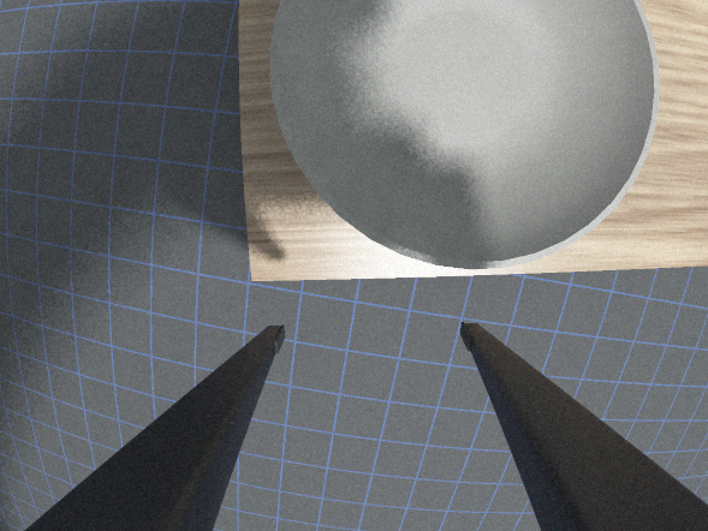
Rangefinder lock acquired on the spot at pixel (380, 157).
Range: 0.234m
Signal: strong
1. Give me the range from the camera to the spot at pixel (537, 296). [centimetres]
26.7 centimetres
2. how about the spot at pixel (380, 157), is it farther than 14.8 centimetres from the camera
yes
